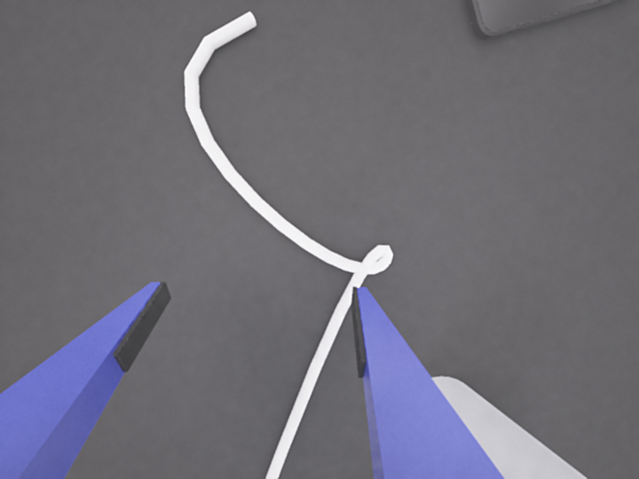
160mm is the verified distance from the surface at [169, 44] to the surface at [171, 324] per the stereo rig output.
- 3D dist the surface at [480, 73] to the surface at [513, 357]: 218mm
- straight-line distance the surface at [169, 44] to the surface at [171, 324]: 160mm
